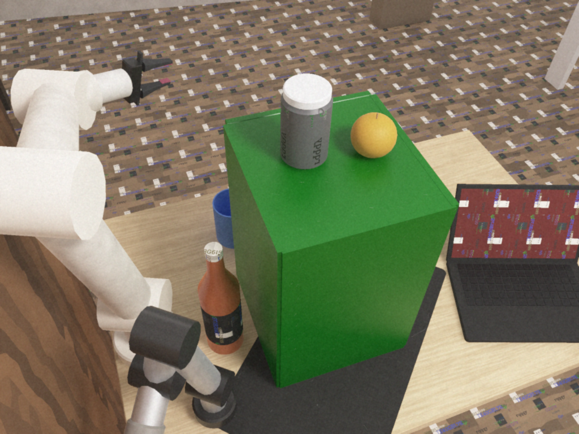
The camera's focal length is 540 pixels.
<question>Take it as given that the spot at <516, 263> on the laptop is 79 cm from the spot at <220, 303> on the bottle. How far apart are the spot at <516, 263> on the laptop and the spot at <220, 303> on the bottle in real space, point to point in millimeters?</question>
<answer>Measured in 3D, the distance from the spot at <516, 263> on the laptop to the spot at <220, 303> on the bottle is 790 mm.</answer>
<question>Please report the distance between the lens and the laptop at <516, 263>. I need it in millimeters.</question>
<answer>The laptop at <516, 263> sits 1382 mm from the camera.</answer>
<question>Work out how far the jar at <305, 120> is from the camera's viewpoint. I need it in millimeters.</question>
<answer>The depth of the jar at <305, 120> is 836 mm.</answer>
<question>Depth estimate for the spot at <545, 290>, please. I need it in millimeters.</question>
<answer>Measured from the camera, the spot at <545, 290> is 1327 mm away.</answer>
